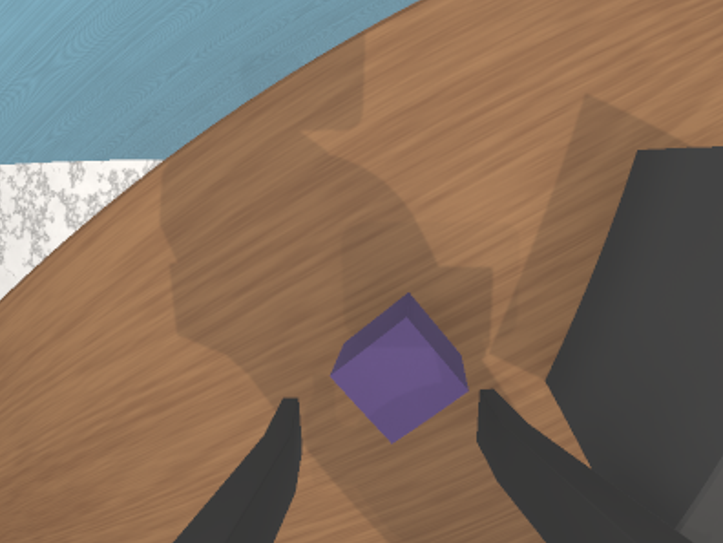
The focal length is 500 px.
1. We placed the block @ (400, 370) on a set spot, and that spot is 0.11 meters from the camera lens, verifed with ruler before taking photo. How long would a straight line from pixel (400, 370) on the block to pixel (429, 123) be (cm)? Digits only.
6
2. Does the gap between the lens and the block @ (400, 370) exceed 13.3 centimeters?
no
